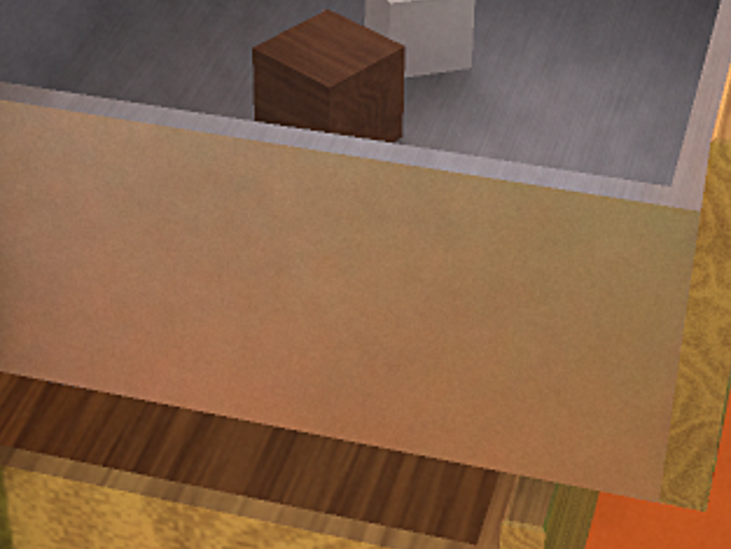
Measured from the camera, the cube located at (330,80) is 594 mm away.
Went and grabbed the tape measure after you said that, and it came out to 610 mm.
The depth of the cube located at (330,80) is 610 mm.
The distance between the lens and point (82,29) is 695 mm.
